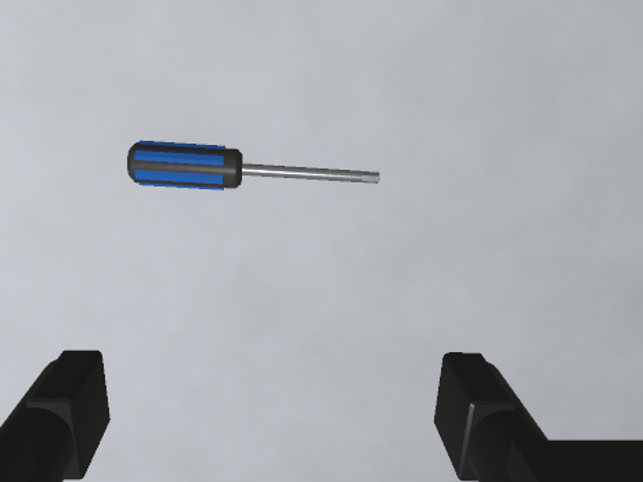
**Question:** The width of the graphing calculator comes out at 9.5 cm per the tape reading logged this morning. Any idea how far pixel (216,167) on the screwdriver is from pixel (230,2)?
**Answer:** Somewhere around 8.8 cm.

